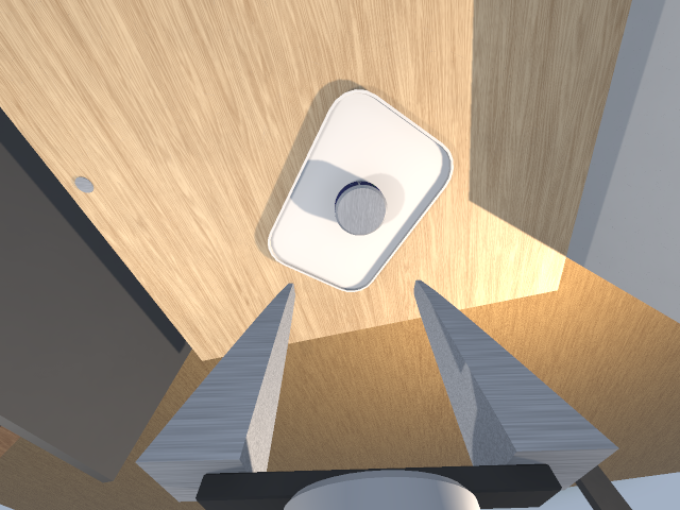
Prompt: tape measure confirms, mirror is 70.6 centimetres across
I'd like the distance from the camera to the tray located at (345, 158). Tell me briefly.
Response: Depth: 38.3 centimetres.

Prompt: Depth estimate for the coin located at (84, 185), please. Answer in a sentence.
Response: The camera is 38.8 centimetres from the coin located at (84, 185).

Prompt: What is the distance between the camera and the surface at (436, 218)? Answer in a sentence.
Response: The camera is 44 centimetres from the surface at (436, 218).

